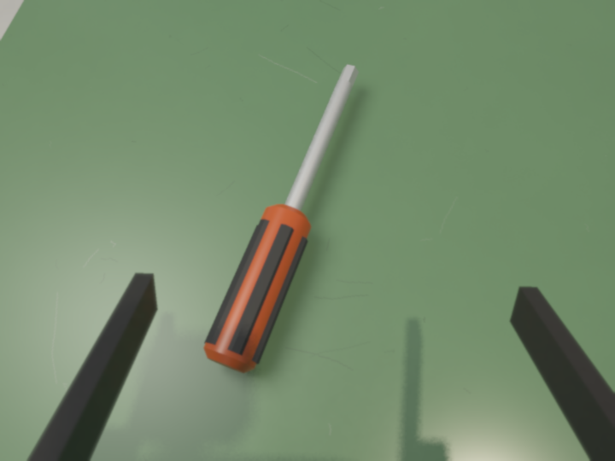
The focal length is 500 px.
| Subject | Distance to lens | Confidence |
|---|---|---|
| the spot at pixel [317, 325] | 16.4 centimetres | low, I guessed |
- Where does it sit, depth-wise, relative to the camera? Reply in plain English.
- The z-distance from the camera to the spot at pixel [317, 325] is 21.2 centimetres.
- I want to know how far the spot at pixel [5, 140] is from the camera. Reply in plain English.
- Measured from the camera, the spot at pixel [5, 140] is 26.8 centimetres away.
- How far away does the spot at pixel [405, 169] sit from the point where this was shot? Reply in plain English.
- The depth of the spot at pixel [405, 169] is 23.8 centimetres.
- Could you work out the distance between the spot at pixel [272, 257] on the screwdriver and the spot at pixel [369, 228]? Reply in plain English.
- The segment joining the spot at pixel [272, 257] on the screwdriver and the spot at pixel [369, 228] has a length of 5.1 centimetres.
